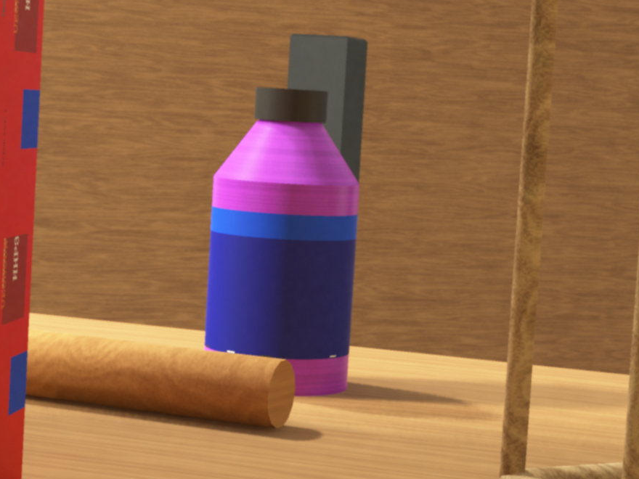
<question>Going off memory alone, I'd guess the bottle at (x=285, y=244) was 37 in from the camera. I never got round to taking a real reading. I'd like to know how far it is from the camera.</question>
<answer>I'd estimate 28.6 in.</answer>
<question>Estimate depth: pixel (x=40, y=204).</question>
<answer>I'd say 160.6 in.</answer>
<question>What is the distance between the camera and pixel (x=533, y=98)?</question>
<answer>It's 20.8 in away.</answer>
